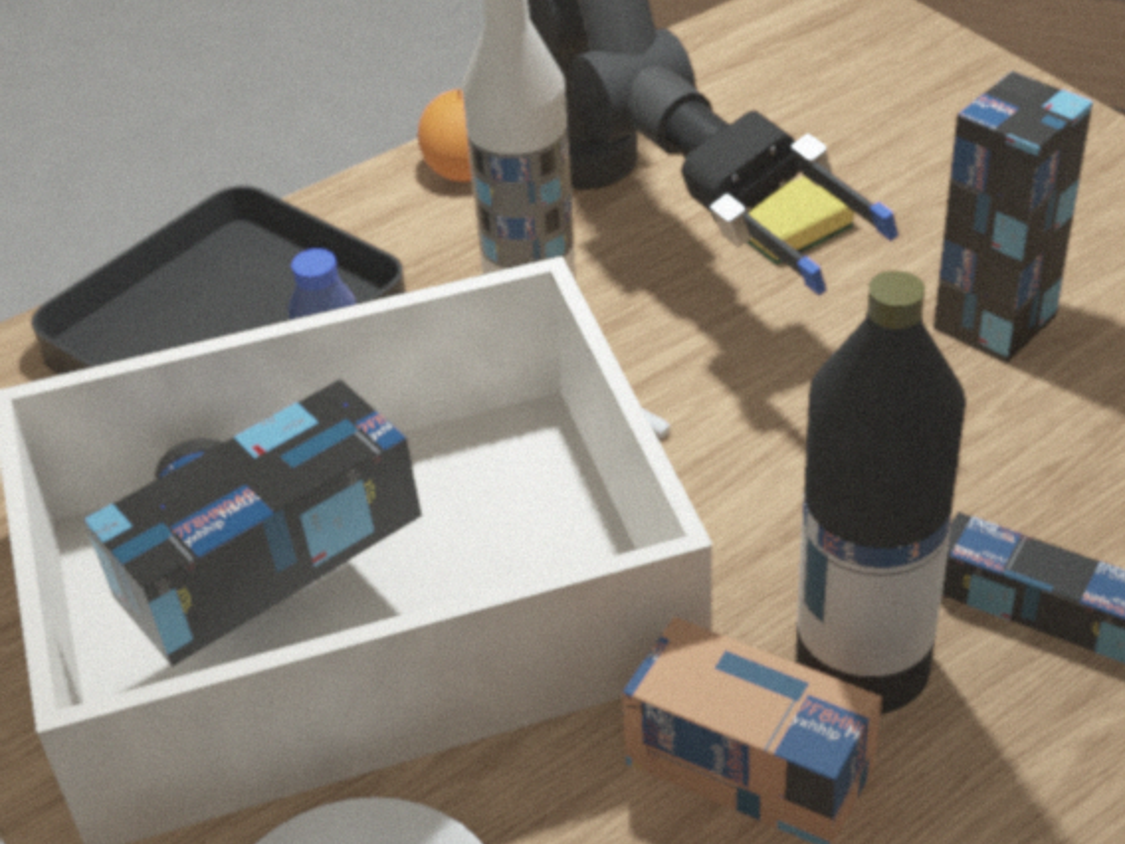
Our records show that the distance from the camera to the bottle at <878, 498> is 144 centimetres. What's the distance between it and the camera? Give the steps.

Distance from the camera ≈ 144.0 cm (as stated)
There's nothing to calculate: the depth is 144.0 cm.
